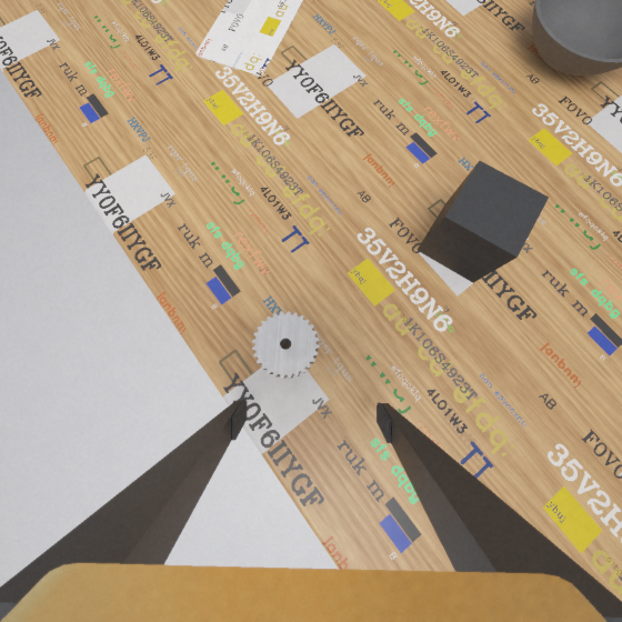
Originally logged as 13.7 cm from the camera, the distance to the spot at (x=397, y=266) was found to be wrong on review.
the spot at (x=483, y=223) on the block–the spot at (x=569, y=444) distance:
13 cm
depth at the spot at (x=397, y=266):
18.6 cm
